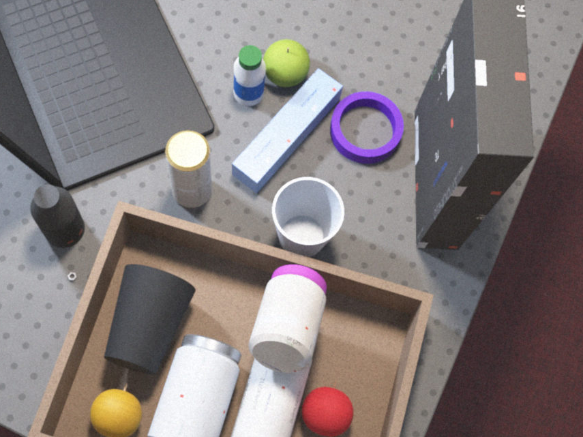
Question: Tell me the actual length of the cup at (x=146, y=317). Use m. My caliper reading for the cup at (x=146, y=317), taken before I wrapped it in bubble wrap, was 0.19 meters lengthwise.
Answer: 0.19 meters

